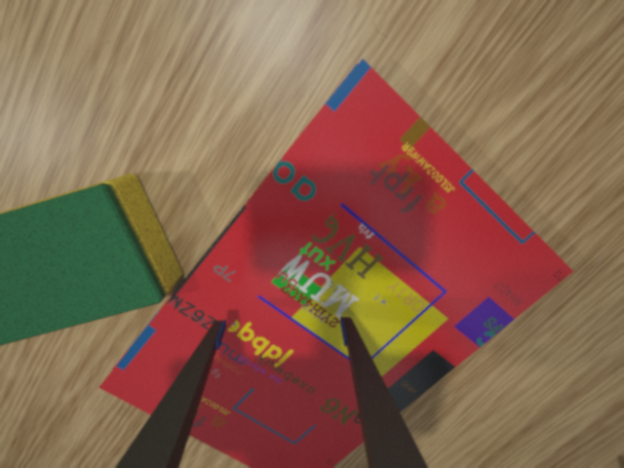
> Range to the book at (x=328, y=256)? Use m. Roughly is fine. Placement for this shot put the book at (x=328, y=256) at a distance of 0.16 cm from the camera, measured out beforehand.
Roughly 0.16 meters. The 0.16 cm figure must have the wrong number or unit.
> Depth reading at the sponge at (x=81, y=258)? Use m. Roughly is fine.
0.15 meters
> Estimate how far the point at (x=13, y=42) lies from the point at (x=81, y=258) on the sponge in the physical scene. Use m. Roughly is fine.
0.1 meters
